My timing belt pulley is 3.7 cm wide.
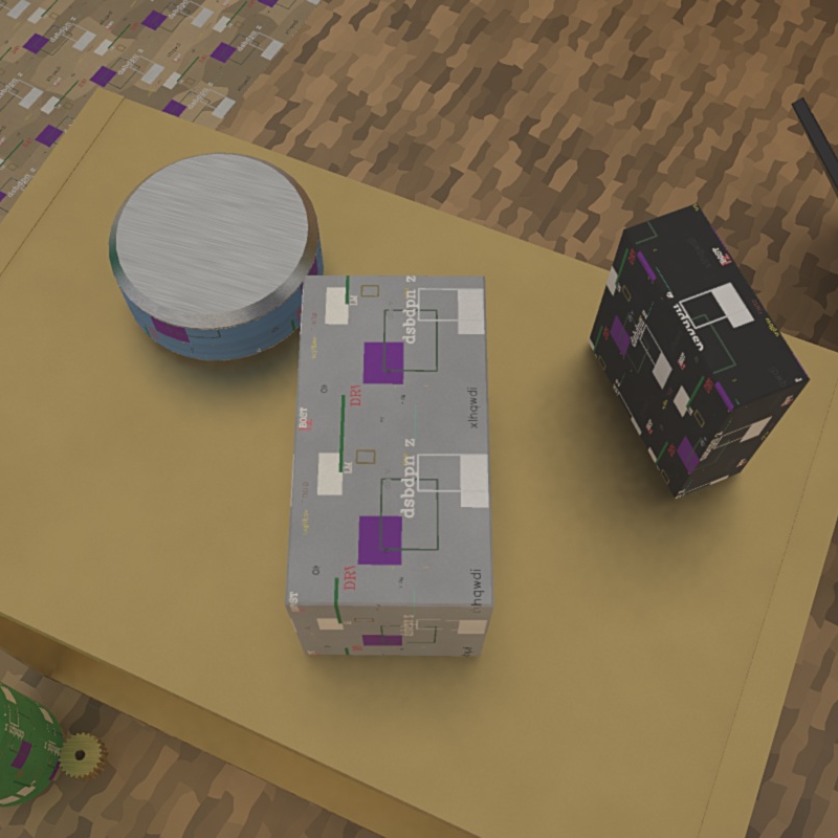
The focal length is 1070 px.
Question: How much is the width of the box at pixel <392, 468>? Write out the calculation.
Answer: Distance ~ 34.6 cm
Endpoints: (293, 466), (489, 466)
Apparent size = 489 - 293 = 196 px
Actual size = distance * apparent size / focal length = 34.6 * 196 / 1070 = 6.3 cm
